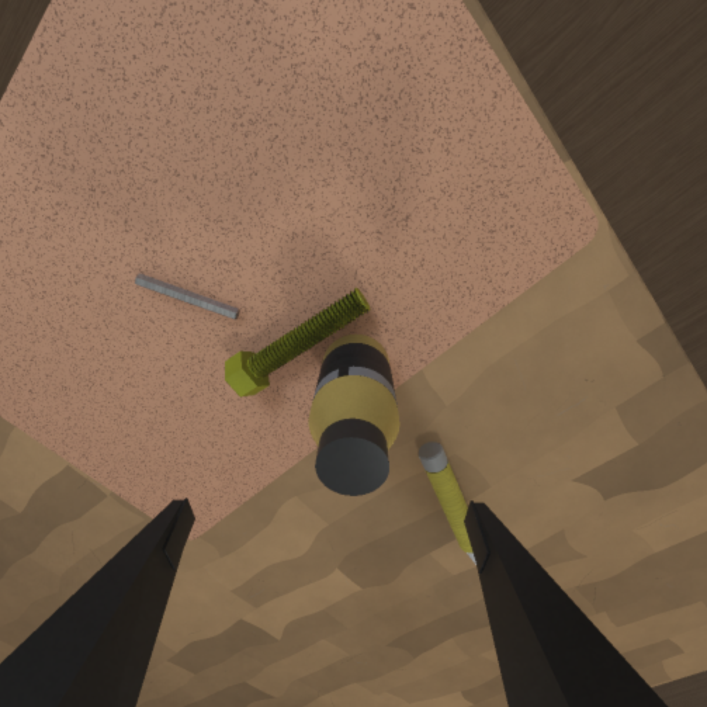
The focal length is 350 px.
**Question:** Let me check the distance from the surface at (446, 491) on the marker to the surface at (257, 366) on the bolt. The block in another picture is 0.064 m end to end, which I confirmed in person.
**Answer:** Roughly 0.157 m in a straight line.

